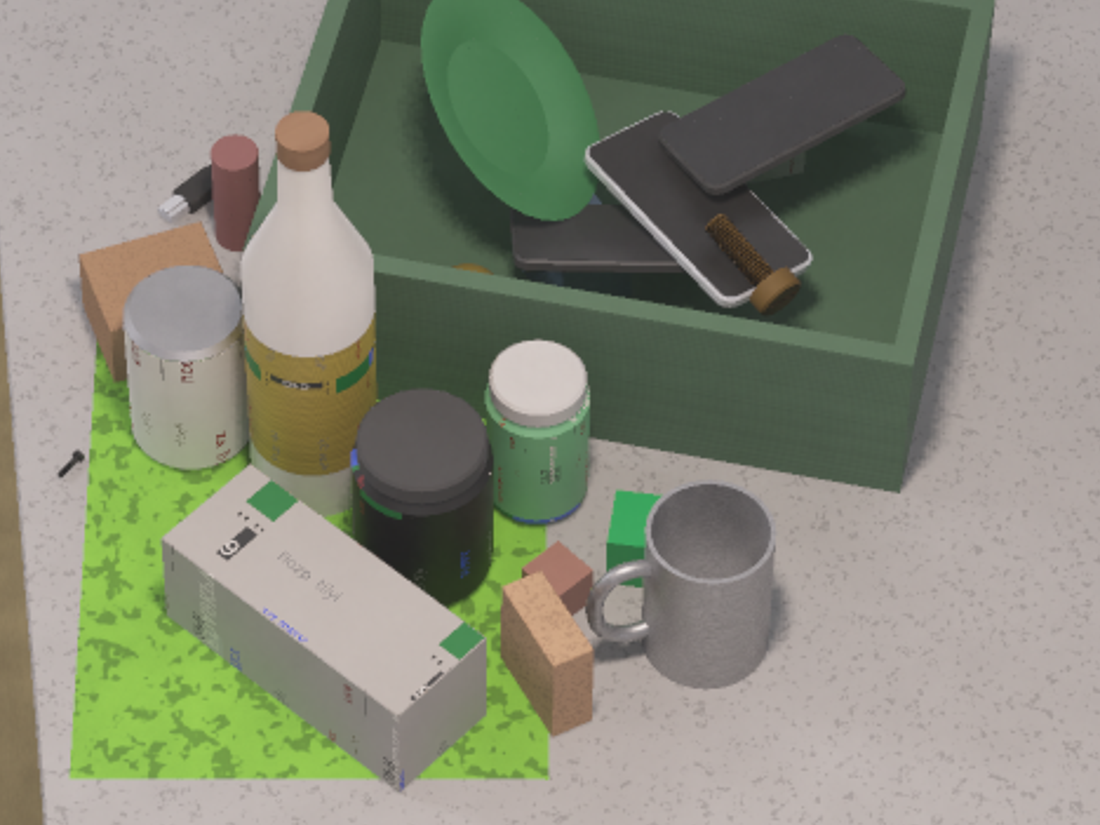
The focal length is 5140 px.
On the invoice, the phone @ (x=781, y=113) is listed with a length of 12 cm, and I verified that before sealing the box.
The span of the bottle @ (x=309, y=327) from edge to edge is 6 cm.
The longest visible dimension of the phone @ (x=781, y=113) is 12 cm.
